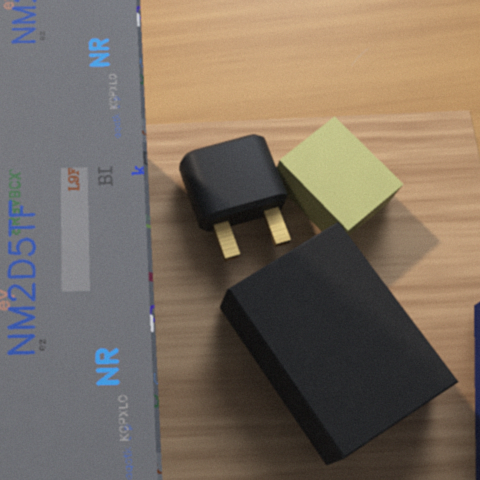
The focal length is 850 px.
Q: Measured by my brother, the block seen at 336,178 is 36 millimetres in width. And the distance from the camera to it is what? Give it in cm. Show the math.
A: True span = 3.6 cm (given)
Opposite edges: (300, 143), (370, 216)
Span in pixels = sqrt((370 - 300)^2 + (216 - 143)^2) = 101 px
Depth = focal length * true span / span in pixels = 850 * 3.6 / 101 = 30.3 cm
